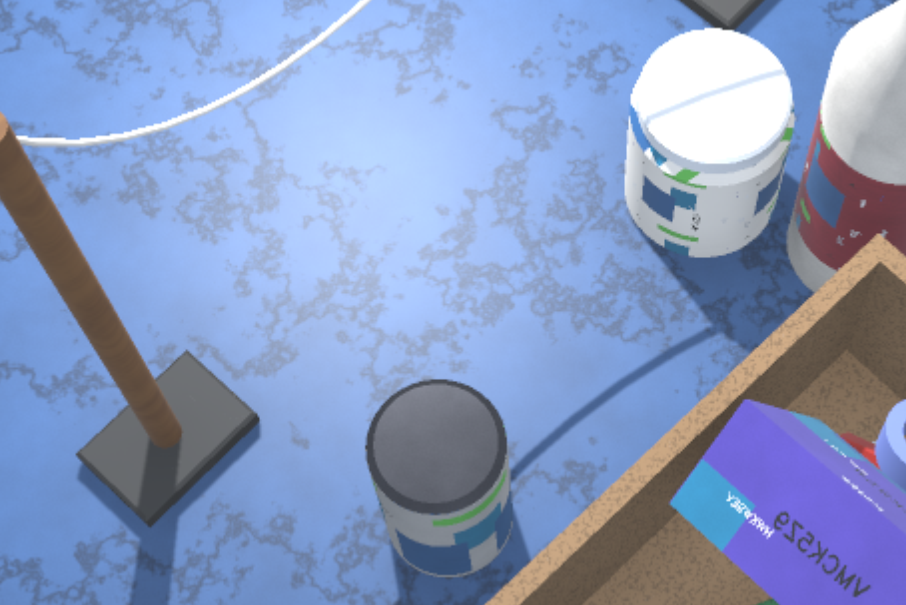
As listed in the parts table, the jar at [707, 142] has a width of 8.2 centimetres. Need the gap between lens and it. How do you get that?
Actual span ≈ 8.2 cm (as stated)
Edge pixels: (627, 138), (786, 148)
Apparent span = √((786 − 627)² + (148 − 138)²) = 159 px
Focal length ≈ 1840 px
Distance = focal length × actual span / apparent span = 1840 × 8.2 / 159 = 94.9 cm
